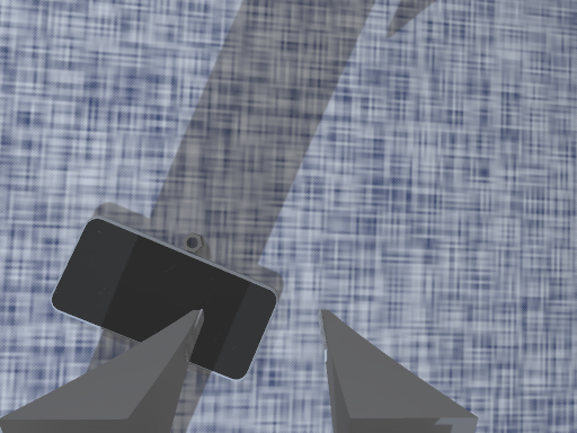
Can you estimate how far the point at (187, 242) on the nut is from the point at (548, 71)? Just about 32.8cm.
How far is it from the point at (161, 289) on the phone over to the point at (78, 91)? About 15.8cm apart.
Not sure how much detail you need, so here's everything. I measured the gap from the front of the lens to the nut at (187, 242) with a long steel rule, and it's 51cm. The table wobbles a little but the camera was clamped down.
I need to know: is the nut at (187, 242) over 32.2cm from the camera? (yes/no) yes
